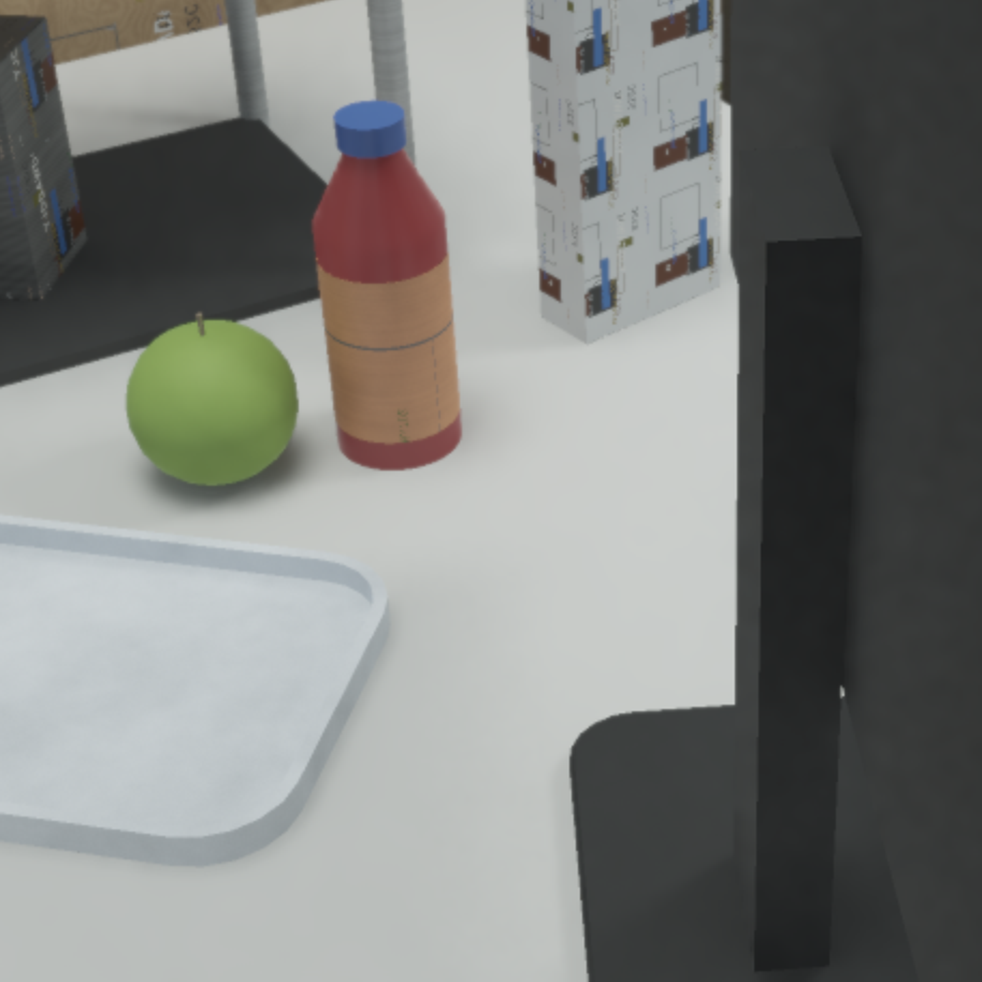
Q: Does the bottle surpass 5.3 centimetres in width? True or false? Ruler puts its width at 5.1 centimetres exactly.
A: False.
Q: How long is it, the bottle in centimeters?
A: 15.3 centimetres.
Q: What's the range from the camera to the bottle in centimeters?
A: 83.2 centimetres.
